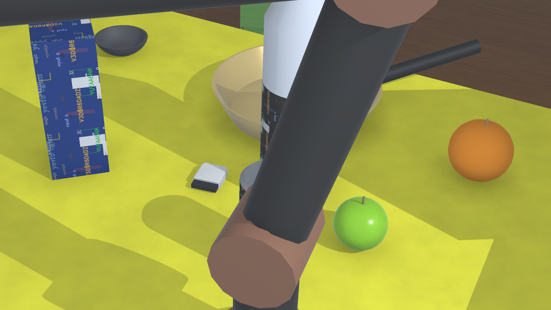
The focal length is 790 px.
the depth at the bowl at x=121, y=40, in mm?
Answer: Maybe 1285 mm.
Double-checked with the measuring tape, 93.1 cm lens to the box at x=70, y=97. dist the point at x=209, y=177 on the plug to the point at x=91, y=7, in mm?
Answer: Straight line: 466 mm.
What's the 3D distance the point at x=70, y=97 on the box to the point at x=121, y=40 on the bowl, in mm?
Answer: 374 mm
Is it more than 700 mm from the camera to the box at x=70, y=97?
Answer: yes
